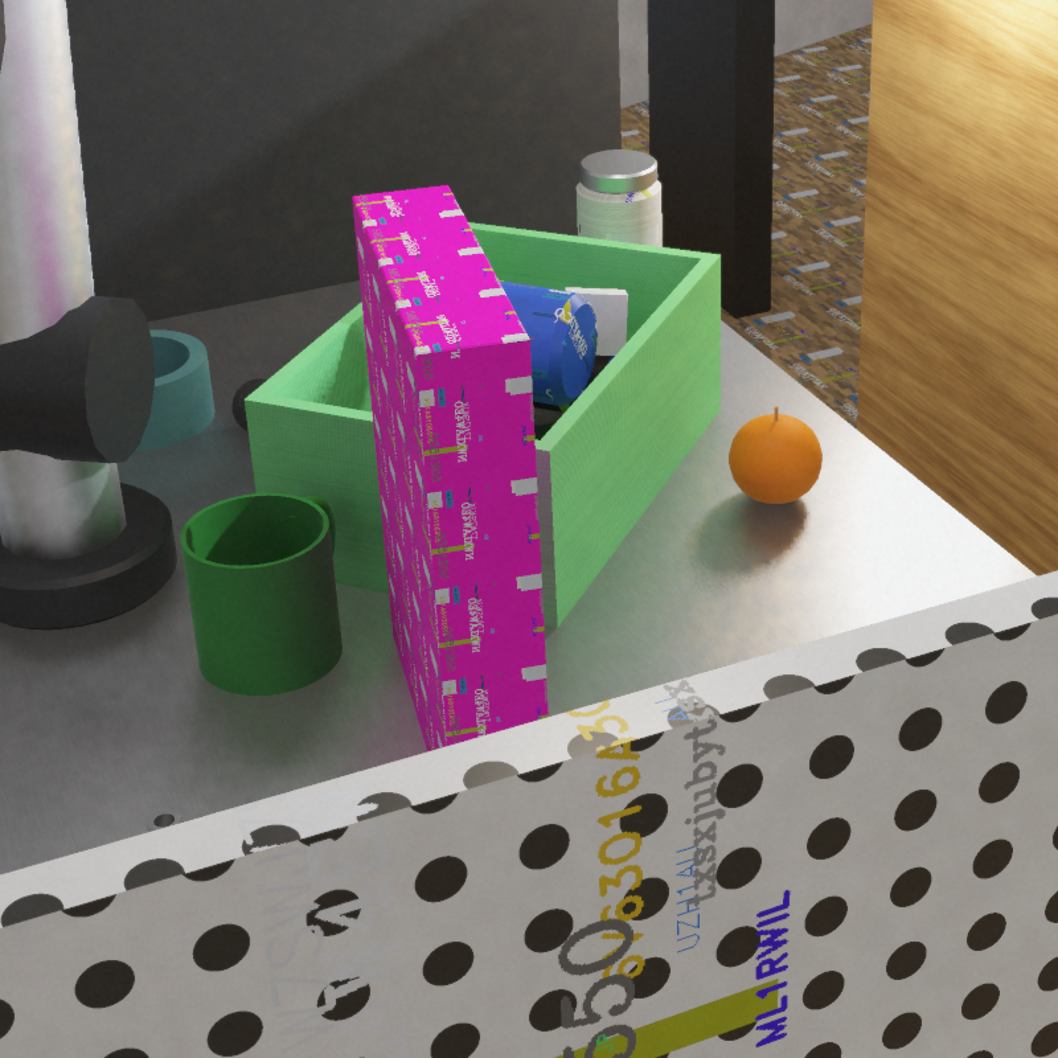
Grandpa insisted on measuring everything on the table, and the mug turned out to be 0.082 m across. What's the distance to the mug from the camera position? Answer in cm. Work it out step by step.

Actual span = 8.2 cm (given)
Endpoints: (189, 603), (335, 585)
Apparent span = sqrt((335 - 189)^2 + (603 - 585)^2) = 147 px
Focal length ≈ 1990 px
Depth = focal length * actual span / apparent span = 1990 * 8.2 / 147 = 111.0 cm
